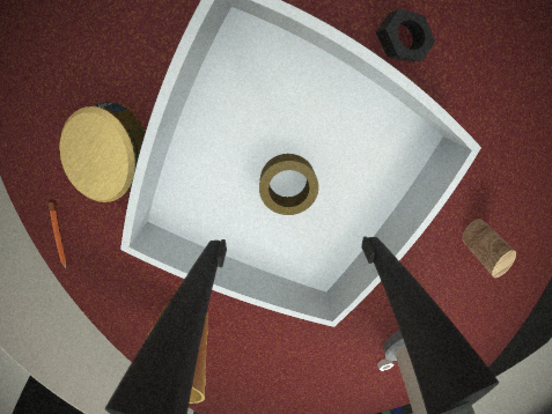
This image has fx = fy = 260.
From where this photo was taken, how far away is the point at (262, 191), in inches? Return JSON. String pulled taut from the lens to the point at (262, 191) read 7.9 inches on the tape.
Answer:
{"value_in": 7.9}
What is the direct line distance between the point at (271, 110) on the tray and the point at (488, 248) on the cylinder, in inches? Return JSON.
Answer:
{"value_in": 10.4}
